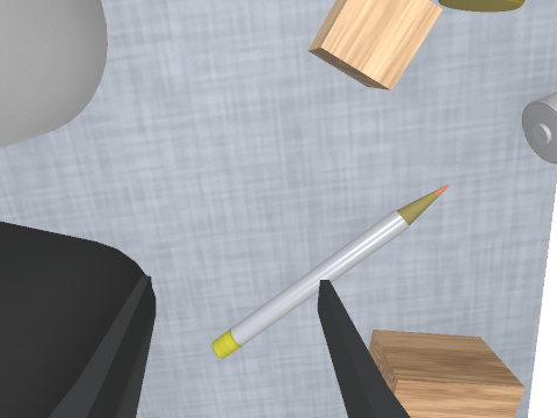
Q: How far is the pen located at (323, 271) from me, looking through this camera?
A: 14.7 cm
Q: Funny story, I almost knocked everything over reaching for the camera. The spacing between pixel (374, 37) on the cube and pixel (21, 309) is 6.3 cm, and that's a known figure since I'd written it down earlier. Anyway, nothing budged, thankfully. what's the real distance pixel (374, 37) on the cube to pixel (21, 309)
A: 6.3 cm
